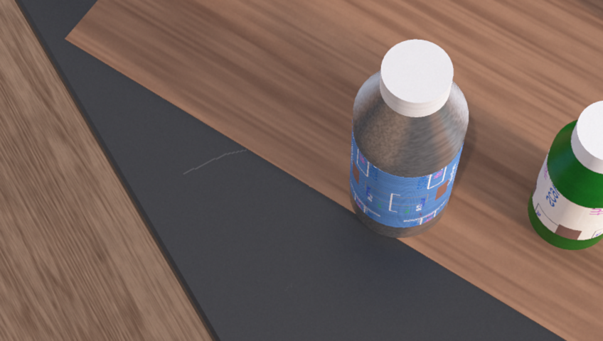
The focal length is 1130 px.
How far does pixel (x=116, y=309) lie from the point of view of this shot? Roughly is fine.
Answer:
about 138 cm
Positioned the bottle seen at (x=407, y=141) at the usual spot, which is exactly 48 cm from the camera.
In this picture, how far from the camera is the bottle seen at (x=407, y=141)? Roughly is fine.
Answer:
48 cm
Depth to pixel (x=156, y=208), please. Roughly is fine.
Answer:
about 58 cm
